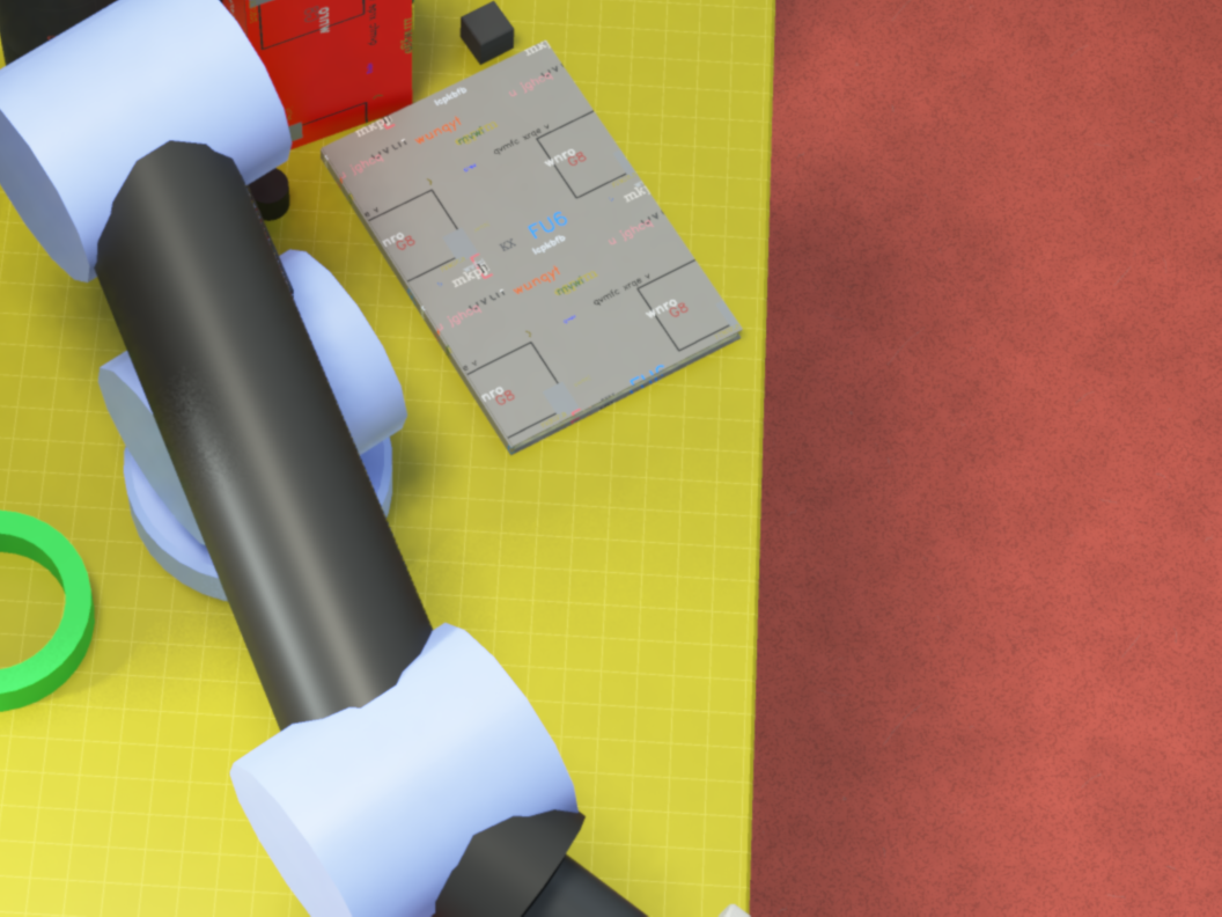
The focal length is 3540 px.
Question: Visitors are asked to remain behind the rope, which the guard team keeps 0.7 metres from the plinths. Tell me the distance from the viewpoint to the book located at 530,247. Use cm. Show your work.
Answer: Physical size ≈ 14.5 cm
Edges: (420, 314), (637, 175)
Size in the image = √((637 - 420)² + (314 - 175)²) = 258 px
Depth = focal length × physical size / size in the image = 3540 × 14.5 / 258 = 199.0 cm
